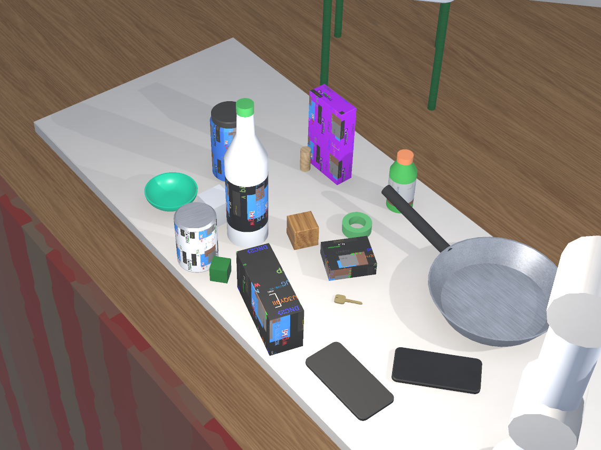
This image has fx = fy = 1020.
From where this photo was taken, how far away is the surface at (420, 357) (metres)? 1.68 m
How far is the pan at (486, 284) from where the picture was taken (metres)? 1.81 m
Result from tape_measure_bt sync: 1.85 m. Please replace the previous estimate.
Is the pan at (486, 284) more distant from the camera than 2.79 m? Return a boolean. False
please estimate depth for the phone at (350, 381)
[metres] 1.68 m
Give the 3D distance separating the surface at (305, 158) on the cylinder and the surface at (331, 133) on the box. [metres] 0.1 m
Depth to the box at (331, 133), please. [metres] 1.97 m
